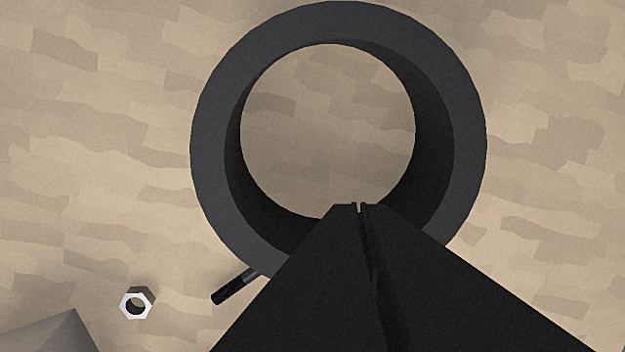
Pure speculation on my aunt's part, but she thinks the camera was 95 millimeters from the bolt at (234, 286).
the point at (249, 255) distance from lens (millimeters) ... 154
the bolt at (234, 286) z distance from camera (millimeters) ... 201
